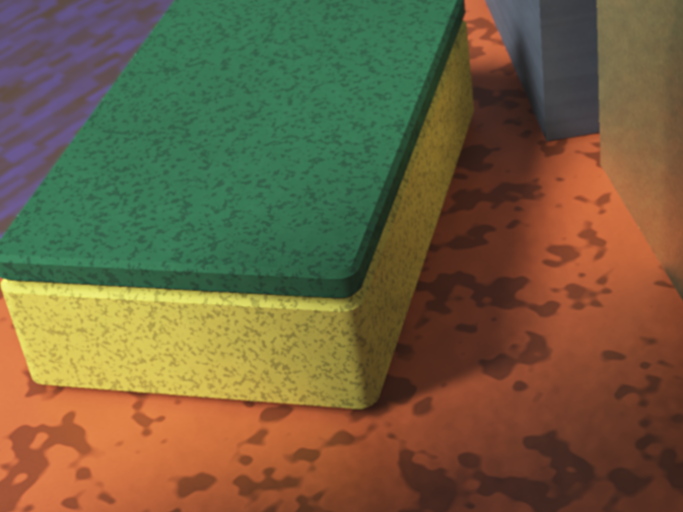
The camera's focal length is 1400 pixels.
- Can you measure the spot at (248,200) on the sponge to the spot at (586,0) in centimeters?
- 9.2 centimeters
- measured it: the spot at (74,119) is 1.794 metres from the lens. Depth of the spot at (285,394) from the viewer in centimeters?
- 25.4 centimeters
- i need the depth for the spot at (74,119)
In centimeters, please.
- 179.4 centimeters
